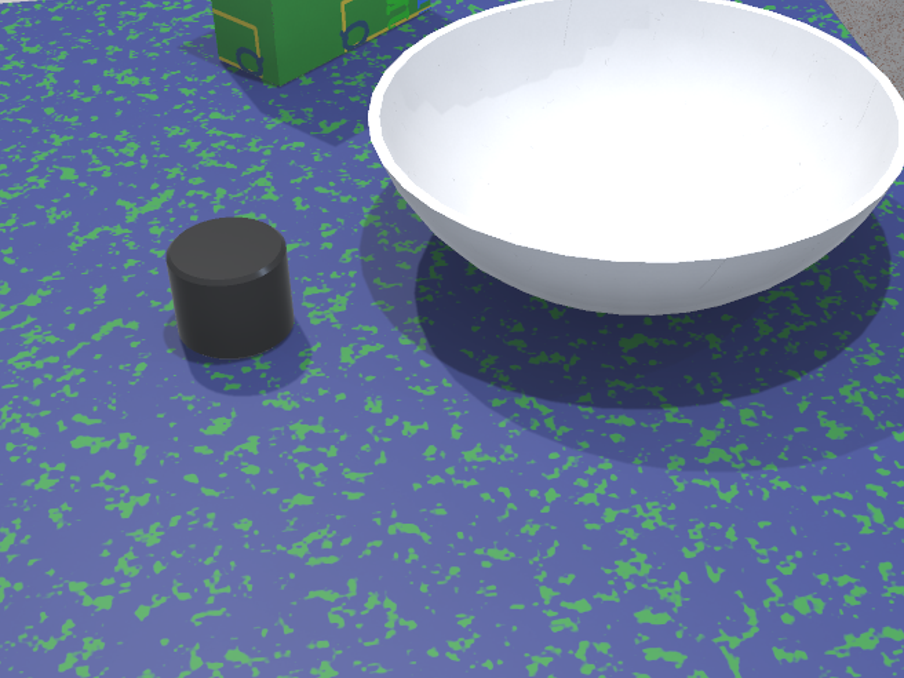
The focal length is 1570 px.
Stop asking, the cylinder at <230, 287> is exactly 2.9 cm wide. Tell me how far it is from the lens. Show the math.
Physical size = 2.9 cm (given)
Opposite edges: (173, 295), (290, 280)
Size in the image = sqrt((290 - 173)**2 + (295 - 280)**2) = 118 px
Distance from the camera = focal length * physical size / size in the image = 1570 * 2.9 / 118 = 38.6 cm
